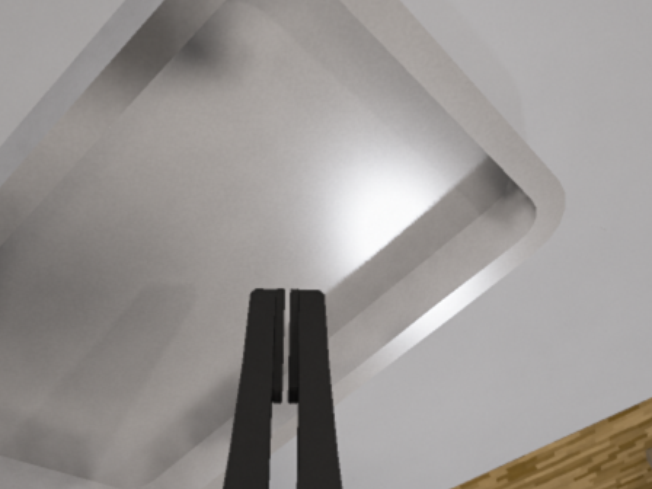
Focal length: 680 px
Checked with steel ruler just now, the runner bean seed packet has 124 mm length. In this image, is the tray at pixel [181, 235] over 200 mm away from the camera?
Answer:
no
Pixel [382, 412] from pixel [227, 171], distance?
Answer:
121 mm
